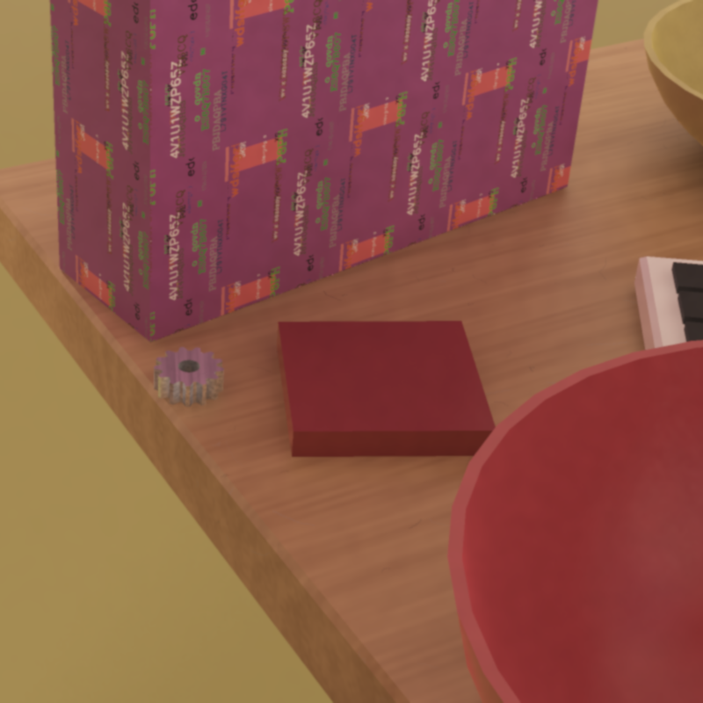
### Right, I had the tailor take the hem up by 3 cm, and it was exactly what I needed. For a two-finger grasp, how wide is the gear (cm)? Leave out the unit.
2.1

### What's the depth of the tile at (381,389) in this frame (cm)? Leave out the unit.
48.3

